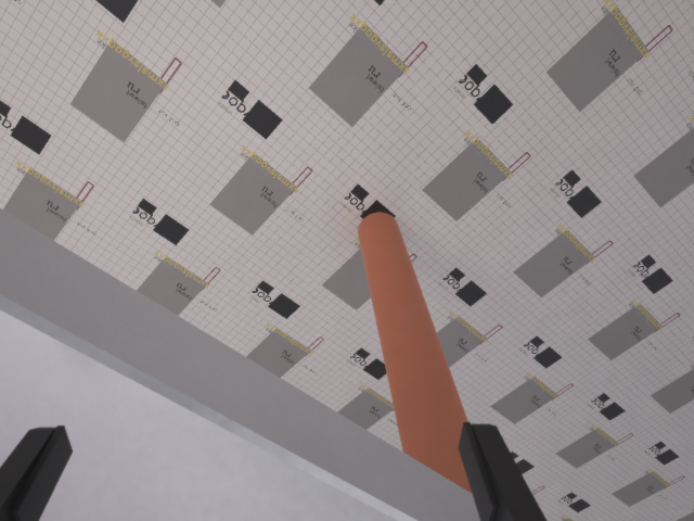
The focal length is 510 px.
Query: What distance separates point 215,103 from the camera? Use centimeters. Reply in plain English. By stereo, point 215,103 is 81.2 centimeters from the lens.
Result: That's given as 81.2 centimeters.
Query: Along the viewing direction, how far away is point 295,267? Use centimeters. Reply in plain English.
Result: The camera is 98.5 centimeters from point 295,267.
